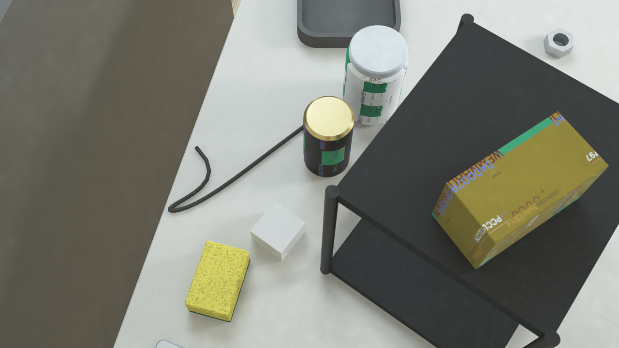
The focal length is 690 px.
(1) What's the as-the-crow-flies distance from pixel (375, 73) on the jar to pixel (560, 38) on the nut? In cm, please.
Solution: approx. 36.5 centimeters
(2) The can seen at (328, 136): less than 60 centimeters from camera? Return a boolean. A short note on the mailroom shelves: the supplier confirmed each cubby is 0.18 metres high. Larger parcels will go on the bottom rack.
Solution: false
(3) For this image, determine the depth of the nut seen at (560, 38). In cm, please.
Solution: approx. 106.8 centimeters
